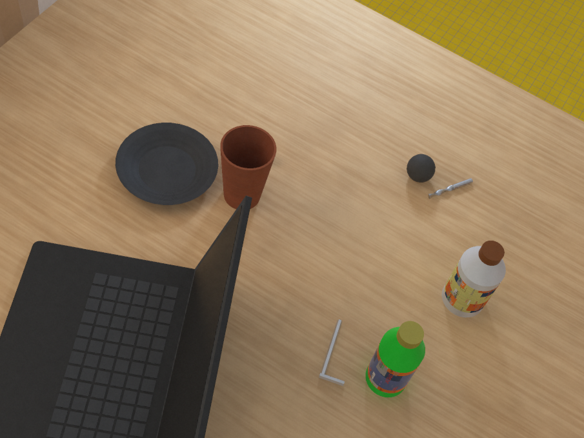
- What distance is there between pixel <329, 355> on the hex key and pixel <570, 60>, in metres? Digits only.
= 1.568
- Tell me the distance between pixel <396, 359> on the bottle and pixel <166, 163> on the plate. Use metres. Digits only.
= 0.459
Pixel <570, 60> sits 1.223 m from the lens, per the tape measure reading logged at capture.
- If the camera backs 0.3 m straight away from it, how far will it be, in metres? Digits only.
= 1.523
